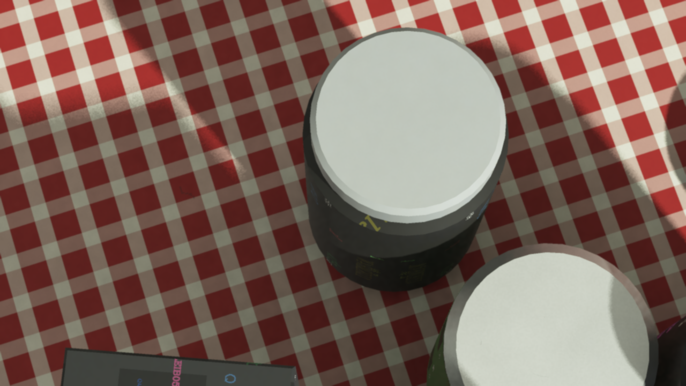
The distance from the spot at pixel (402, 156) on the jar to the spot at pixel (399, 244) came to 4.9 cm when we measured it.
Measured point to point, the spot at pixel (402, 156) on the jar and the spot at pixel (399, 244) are 4.9 cm apart.
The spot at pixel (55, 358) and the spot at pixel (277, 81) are 17.2 cm apart.
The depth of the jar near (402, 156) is 60.1 cm.
